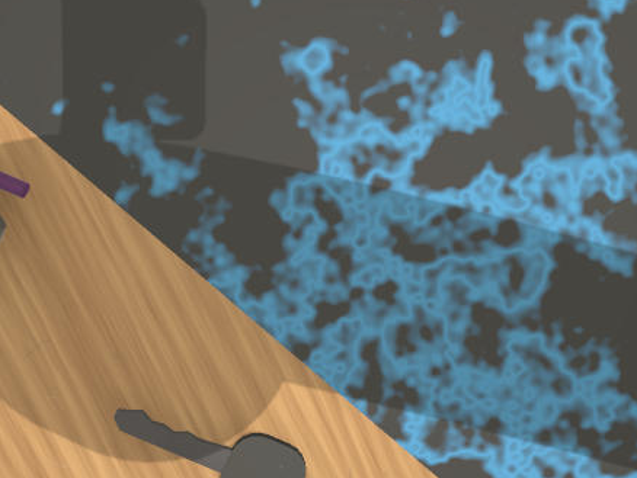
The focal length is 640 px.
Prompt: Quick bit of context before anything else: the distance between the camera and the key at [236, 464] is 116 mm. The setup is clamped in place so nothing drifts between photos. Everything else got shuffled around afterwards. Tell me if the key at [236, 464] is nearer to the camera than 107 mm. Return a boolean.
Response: false

